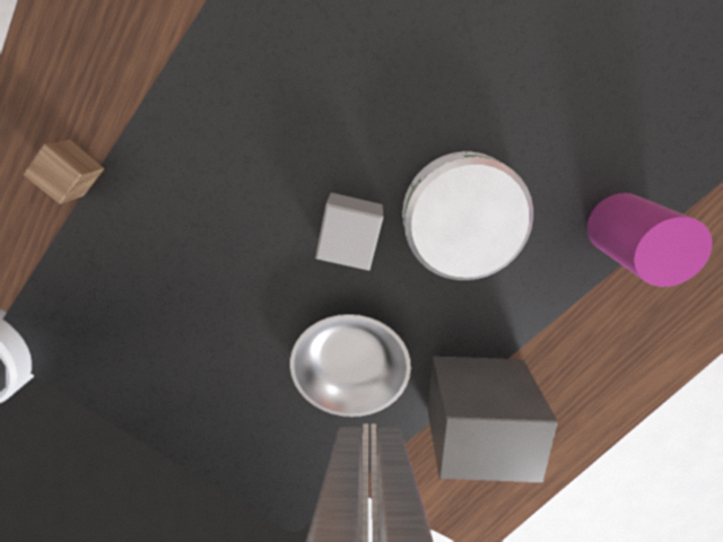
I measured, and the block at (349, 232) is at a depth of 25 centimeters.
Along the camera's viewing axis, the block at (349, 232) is 25 centimeters out.
